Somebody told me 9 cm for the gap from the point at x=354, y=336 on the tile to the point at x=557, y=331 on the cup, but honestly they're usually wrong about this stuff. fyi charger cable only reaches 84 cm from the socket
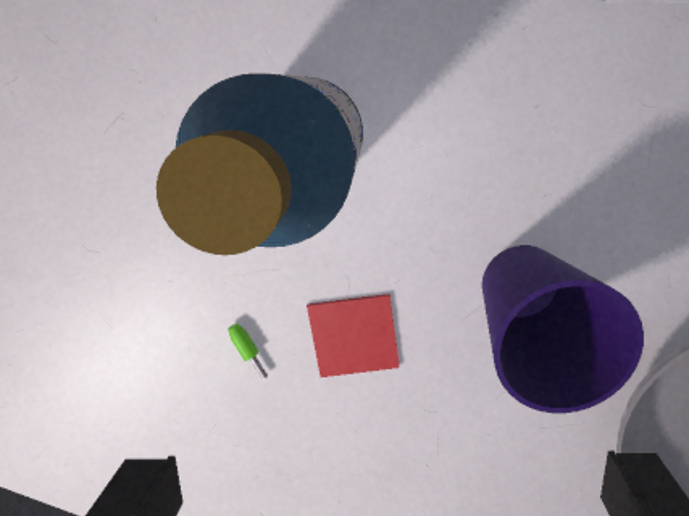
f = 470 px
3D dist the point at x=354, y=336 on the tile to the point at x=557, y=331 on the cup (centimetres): 12
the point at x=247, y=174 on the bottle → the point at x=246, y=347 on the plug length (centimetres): 21
